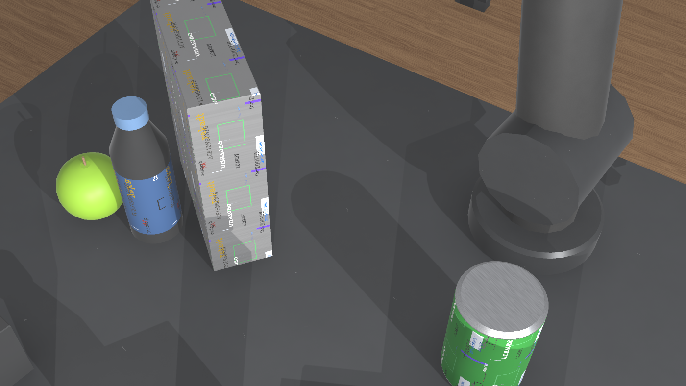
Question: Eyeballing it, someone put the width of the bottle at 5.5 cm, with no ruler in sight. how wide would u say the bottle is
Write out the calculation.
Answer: Distance from the camera ≈ 74.0 cm
Endpoints: (115, 176), (171, 162)
Span in pixels = √((171 − 115)² + (176 − 162)²) = 58 px
Focal length ≈ 810 px
Real span = distance from the camera × span in pixels / focal length = 74.0 × 58 / 810 = 5.3 cm
